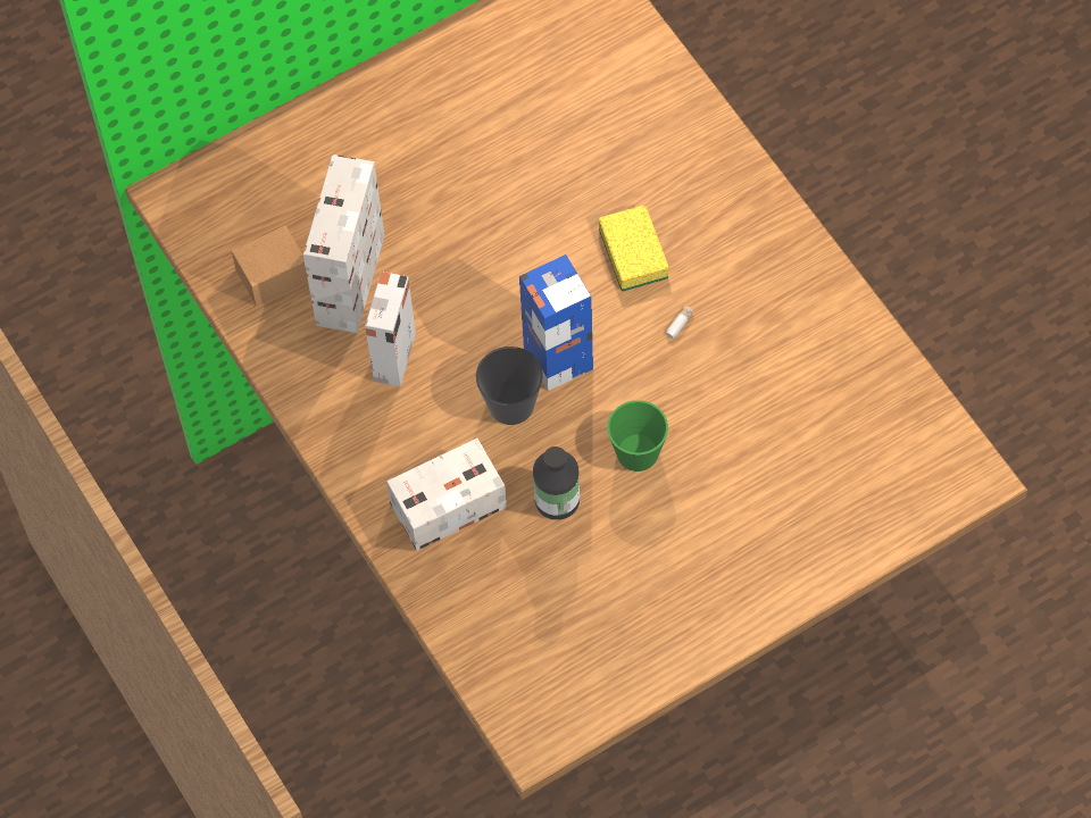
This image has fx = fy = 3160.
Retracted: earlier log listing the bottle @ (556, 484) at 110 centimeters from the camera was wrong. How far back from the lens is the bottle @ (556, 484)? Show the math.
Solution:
Actual size ~ 5.7 cm
Edge pixels: (534, 483), (579, 483)
Size in the image = 579 - 534 = 45 px
Depth = focal length * actual size / size in the image = 3160 * 5.7 / 45 = 400.3 cm
